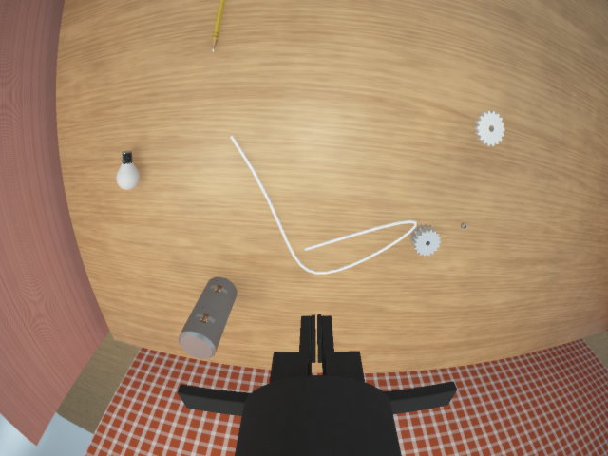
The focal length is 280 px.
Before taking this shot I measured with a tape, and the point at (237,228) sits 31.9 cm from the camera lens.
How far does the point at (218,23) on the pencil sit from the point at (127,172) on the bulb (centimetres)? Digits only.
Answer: 19
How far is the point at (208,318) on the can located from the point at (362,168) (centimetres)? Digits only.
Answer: 23
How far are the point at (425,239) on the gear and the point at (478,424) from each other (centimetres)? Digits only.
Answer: 44.1
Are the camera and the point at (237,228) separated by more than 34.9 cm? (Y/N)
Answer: N
